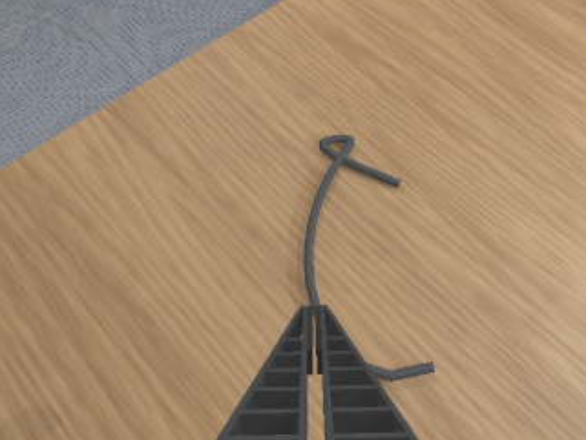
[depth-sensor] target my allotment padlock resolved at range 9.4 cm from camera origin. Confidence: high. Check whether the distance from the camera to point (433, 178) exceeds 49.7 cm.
nope

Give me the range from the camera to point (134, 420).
~24.9 cm

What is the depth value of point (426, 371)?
~25.2 cm

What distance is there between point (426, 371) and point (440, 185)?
~12.8 cm

